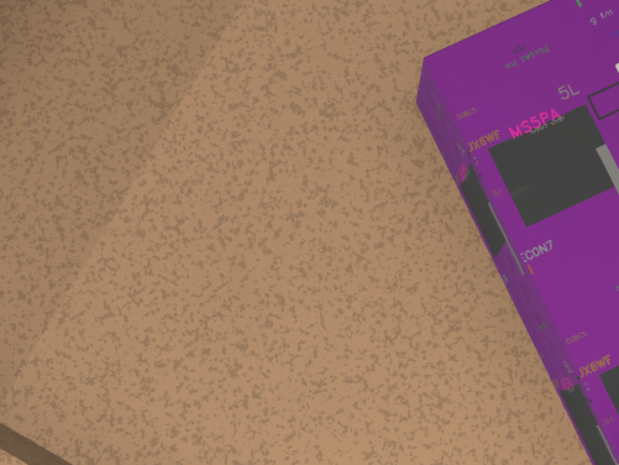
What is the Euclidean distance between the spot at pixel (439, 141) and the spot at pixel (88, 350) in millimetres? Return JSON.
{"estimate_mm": 174}
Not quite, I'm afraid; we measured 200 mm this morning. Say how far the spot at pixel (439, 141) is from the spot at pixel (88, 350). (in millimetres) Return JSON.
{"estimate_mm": 200}
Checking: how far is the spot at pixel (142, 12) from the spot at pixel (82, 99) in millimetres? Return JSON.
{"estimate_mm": 54}
